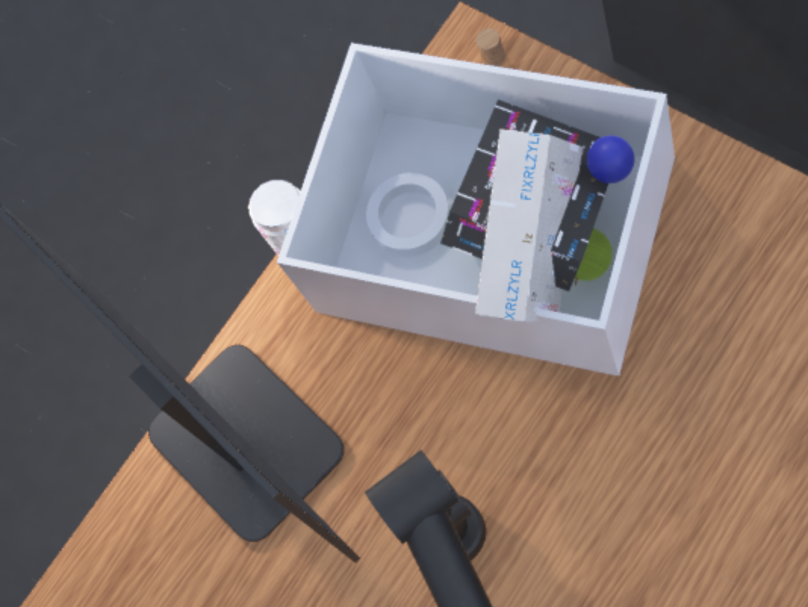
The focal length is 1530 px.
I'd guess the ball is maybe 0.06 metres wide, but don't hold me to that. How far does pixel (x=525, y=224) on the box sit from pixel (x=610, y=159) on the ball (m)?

0.17

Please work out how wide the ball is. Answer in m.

0.05

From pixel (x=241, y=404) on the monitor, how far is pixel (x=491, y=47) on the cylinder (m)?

0.56

